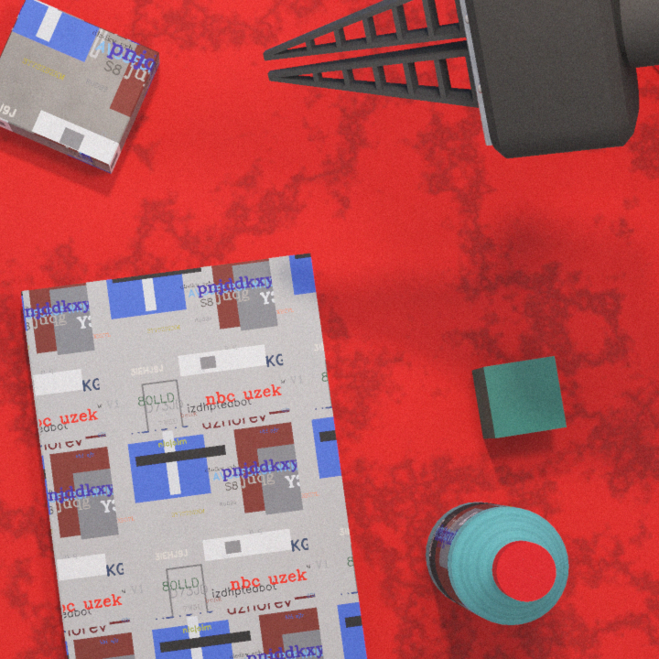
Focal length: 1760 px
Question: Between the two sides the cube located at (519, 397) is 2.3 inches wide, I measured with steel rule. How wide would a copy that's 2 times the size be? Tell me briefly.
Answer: It works out to 4.6 inches.

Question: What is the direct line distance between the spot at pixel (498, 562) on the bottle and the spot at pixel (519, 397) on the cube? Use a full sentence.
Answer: The distance from the spot at pixel (498, 562) on the bottle to the spot at pixel (519, 397) on the cube is 6.8 inches.

